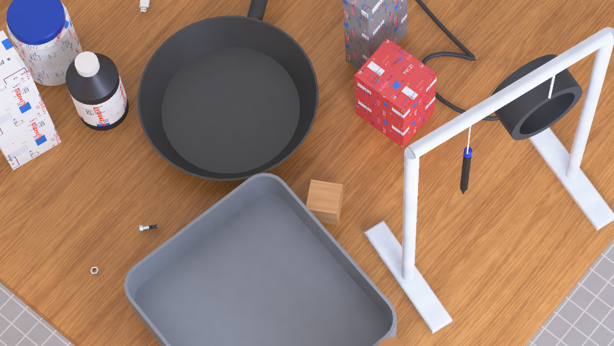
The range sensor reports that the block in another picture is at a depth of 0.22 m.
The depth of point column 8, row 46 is 2.07 m.
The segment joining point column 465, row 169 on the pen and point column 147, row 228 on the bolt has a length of 0.48 m.
